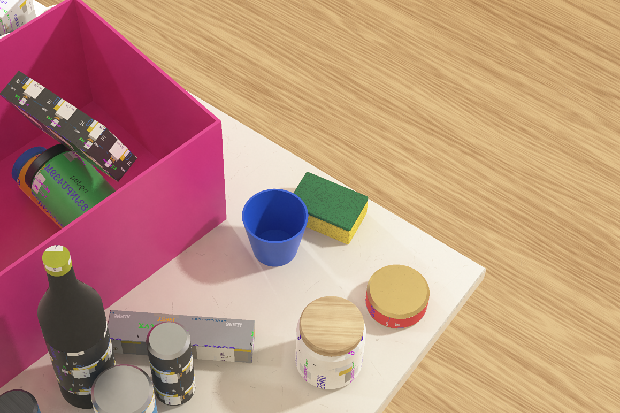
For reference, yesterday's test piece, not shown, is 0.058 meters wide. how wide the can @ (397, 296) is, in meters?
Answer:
About 0.08 meters.
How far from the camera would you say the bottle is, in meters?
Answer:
1.43 meters from the camera.
